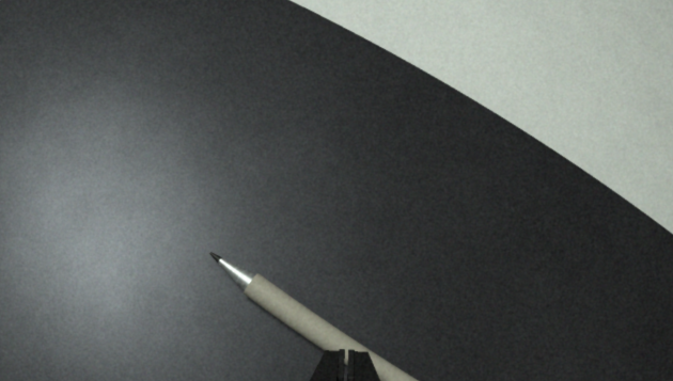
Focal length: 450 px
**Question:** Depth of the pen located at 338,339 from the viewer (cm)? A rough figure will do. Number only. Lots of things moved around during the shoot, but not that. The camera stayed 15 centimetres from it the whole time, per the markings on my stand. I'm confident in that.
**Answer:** 15

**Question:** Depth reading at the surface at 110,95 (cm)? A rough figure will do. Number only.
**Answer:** 18

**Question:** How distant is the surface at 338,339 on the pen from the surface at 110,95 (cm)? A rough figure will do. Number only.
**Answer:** 14

